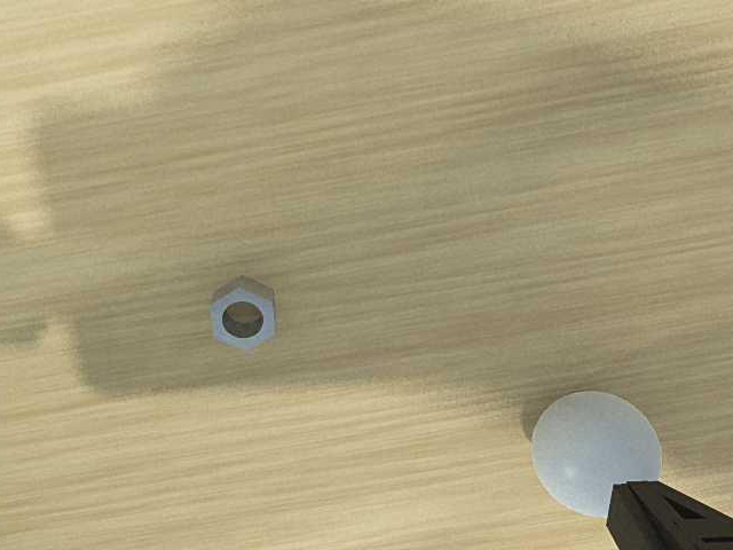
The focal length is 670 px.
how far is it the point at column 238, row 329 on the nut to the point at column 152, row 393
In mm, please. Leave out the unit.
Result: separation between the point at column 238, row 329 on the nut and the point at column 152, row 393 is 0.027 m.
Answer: 27
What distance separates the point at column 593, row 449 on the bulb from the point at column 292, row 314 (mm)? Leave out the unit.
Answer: 66
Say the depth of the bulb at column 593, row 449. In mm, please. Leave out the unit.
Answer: 136
